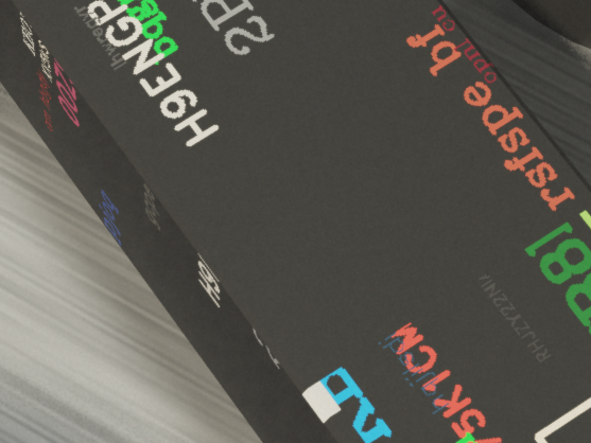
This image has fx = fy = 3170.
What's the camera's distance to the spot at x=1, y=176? Somewhere near 42.7 cm.
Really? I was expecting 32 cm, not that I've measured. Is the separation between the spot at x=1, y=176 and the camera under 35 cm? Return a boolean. False
